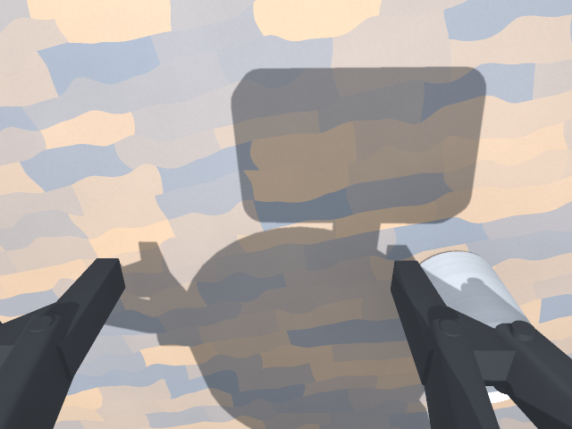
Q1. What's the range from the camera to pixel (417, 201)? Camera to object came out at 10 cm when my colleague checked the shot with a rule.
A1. 10 cm from the camera.

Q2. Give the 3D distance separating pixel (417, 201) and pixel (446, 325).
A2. I get 4 cm.

